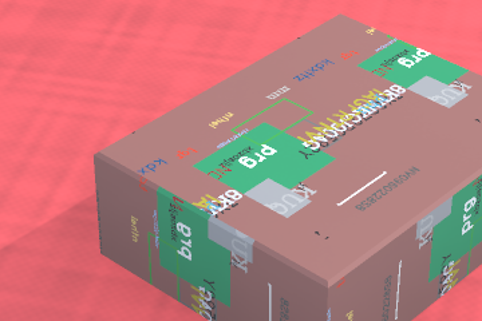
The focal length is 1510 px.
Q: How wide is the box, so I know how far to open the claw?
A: Roughly 84 millimeters.
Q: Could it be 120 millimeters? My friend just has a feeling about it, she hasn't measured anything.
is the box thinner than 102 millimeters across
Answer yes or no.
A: Yes.
